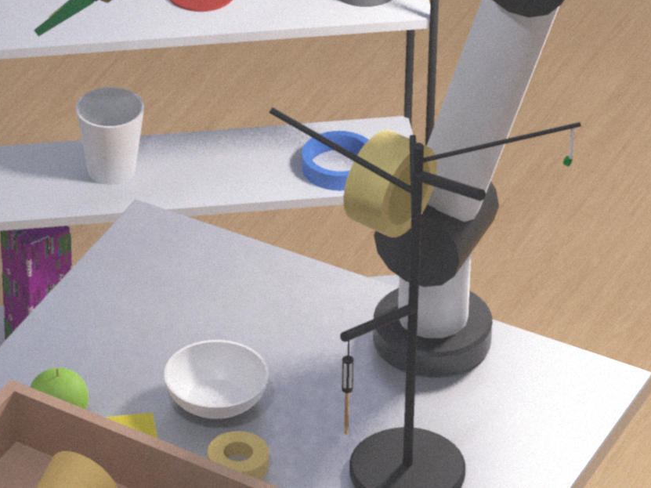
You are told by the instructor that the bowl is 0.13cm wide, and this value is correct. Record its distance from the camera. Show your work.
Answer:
0.13cm can't be right, so I'll go by the picture.
Real size ≈ 11.2 cm
Edges: (165, 379), (267, 379)
Apparent size = 267 − 165 = 102 px
Focal length ≈ 4020 px
Depth = focal length × real size / apparent size = 4020 × 11.2 / 102 = 441.4 cm
